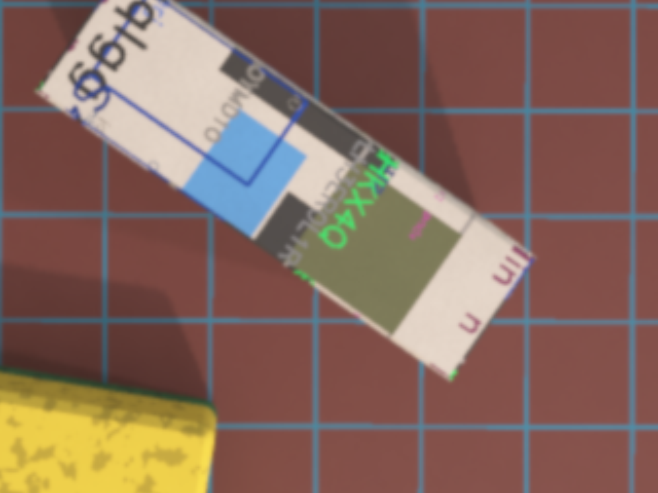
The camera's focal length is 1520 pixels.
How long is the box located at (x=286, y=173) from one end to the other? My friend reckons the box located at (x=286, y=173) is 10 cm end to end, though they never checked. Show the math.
Distance ~ 27.4 cm
Edge pixels: (81, 29), (493, 317)
Apparent size = sqrt((493 - 81)**2 + (317 - 29)**2) = 503 px
True size = distance * apparent size / focal length = 27.4 * 503 / 1520 = 9.1 cm
